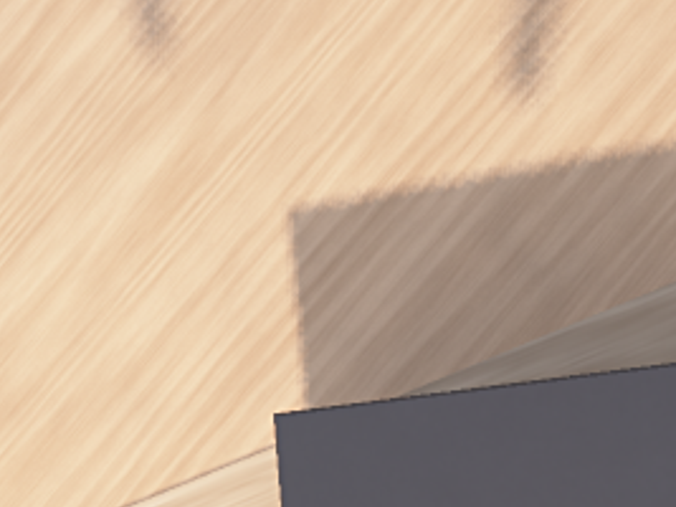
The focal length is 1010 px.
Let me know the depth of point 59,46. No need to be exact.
About 32 cm
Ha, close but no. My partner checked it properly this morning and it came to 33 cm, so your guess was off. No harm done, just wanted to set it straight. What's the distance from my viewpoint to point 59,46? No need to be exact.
33 cm
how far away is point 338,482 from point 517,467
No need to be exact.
About 4 cm
